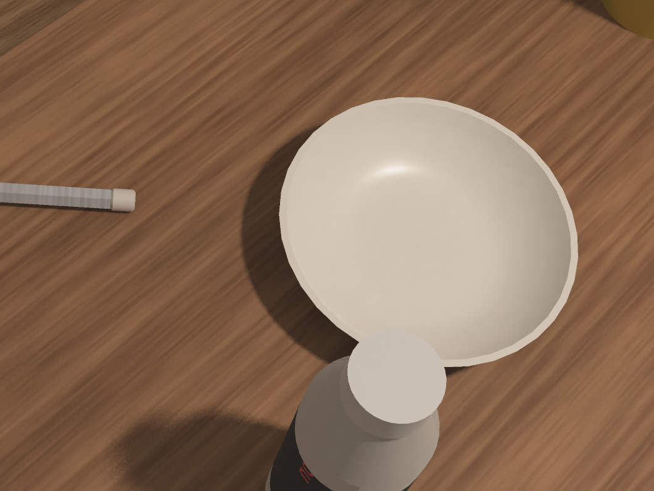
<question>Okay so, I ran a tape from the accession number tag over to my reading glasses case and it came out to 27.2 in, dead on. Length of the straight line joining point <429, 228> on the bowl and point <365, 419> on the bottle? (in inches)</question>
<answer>7.1 in</answer>
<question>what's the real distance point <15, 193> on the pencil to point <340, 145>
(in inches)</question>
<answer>5.3 in</answer>
